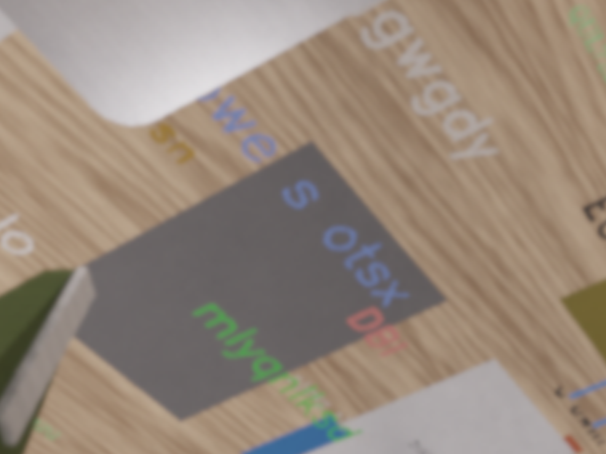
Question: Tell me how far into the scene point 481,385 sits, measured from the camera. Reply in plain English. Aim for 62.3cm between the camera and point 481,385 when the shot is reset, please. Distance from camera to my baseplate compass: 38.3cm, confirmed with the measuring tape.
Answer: Relative to the camera, point 481,385 sits at a depth of 25.4cm.

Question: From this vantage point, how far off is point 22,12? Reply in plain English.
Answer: Point 22,12 is at a depth of 18.9cm.

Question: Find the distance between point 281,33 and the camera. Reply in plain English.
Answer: The depth at point 281,33 is 18.4cm.

